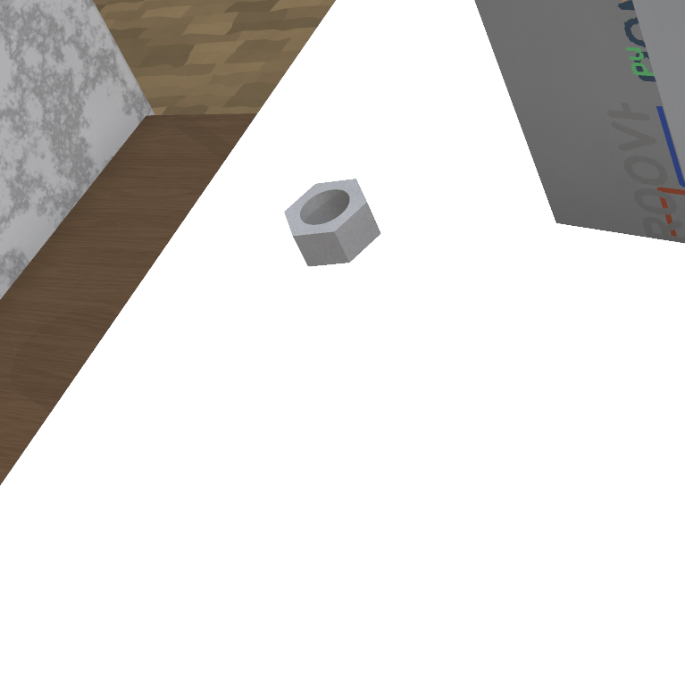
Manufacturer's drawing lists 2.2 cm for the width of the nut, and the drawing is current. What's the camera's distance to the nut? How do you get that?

Real size ≈ 2.2 cm (as stated)
Endpoints: (295, 239), (368, 206)
Size in the image = √((368 - 295)² + (239 - 206)²) = 80 px
Focal length ≈ 1570 px
Distance = focal length · real size / size in the image = 1570 · 2.2 / 80 = 43.2 cm
